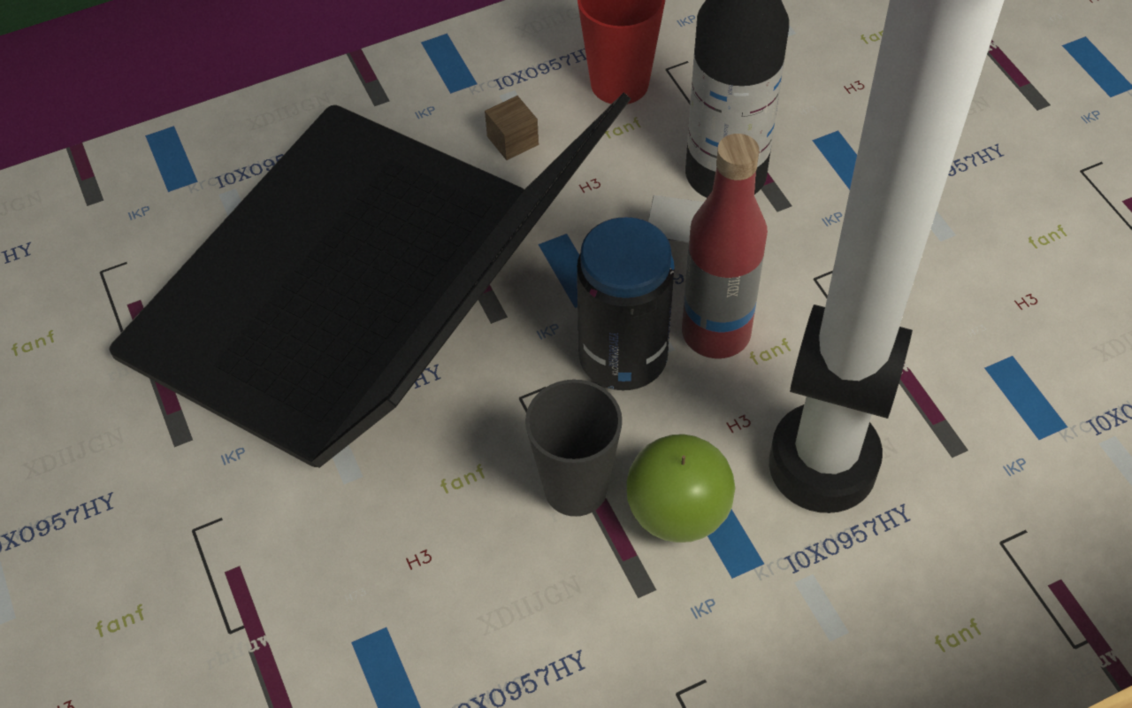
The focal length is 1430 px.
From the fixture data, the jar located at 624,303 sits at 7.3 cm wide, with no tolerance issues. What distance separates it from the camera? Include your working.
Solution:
Physical size = 7.3 cm, as given
Edge pixels: (577, 303), (671, 303)
Size in pixels = 671 - 577 = 94 px
Depth = focal length * physical size / size in pixels = 1430 * 7.3 / 94 = 111.1 cm
